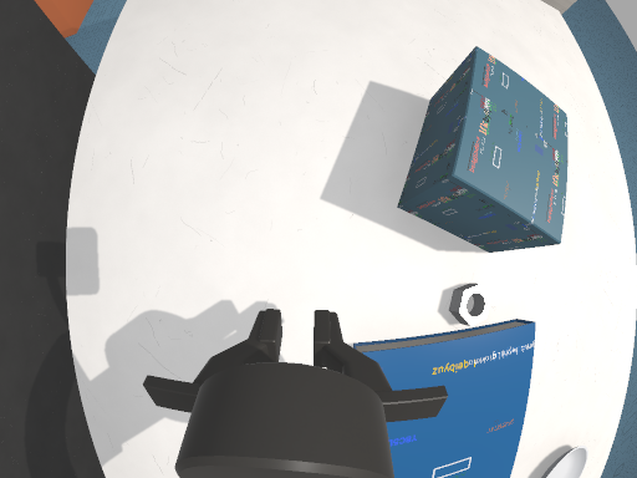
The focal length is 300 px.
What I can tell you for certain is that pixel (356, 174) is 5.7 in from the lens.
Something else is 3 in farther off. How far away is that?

8.7 in.

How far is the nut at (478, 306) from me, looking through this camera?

5.5 in.

